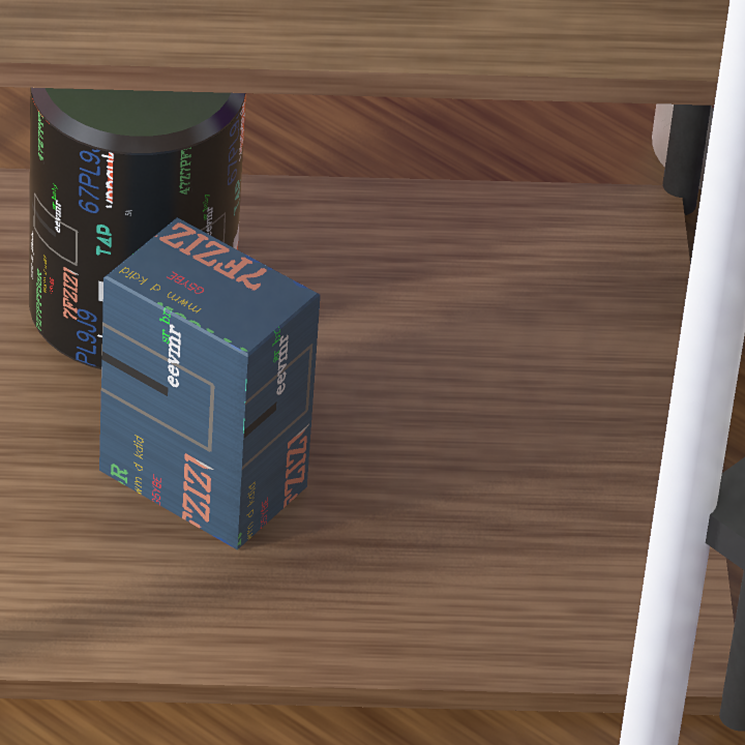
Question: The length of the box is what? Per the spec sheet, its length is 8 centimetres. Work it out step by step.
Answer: Real size ≈ 8.0 cm (from the question)
No estimate is needed, so the answer is 8.0 cm.
